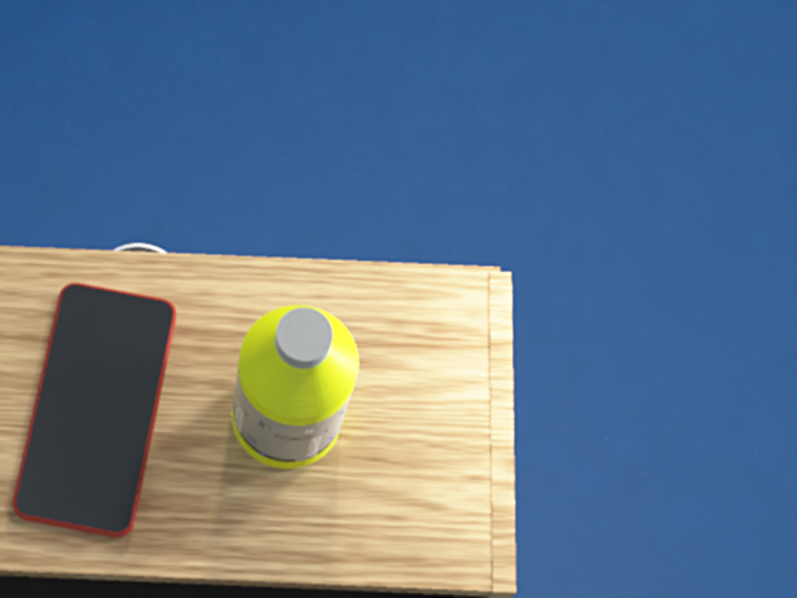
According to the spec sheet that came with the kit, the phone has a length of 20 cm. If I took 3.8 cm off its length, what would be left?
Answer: 16.2 cm
